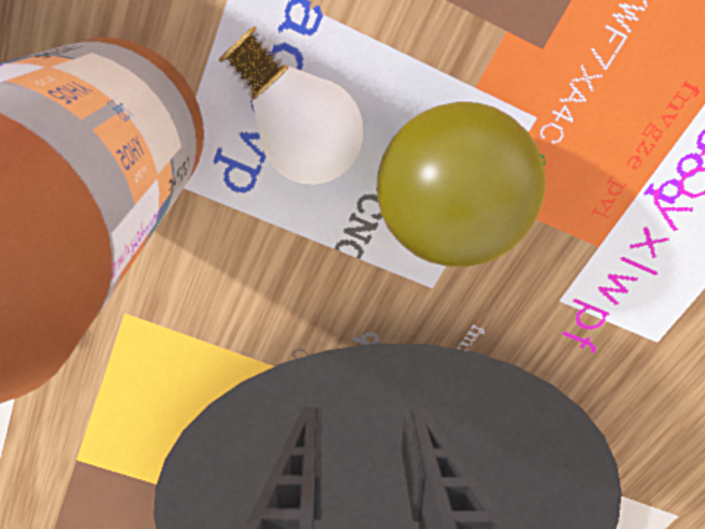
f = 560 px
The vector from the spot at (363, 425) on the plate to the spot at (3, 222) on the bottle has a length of 0.217 metres.
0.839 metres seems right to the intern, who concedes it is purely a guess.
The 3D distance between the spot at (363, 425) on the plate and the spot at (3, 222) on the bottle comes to 0.217 metres.
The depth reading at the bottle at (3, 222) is 0.093 metres.
